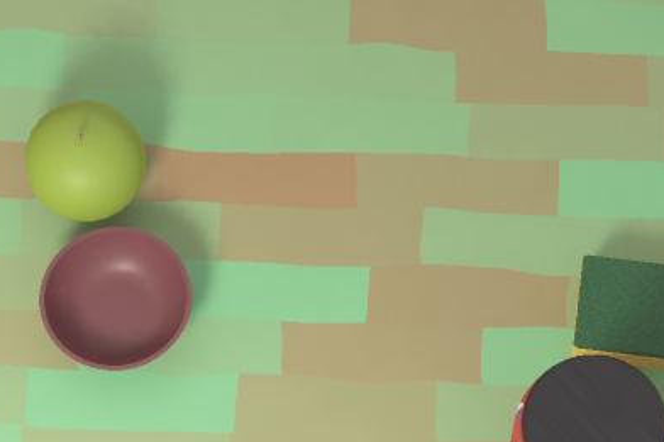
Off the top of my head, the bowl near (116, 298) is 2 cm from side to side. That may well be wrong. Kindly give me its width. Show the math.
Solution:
Distance from the camera ≈ 164.3 cm
Edges: (39, 298), (190, 298)
Size in pixels = 190 - 39 = 151 px
Focal length ≈ 2780 px
True size = distance from the camera · size in pixels / focal length = 164.3 · 151 / 2780 = 8.9 cm
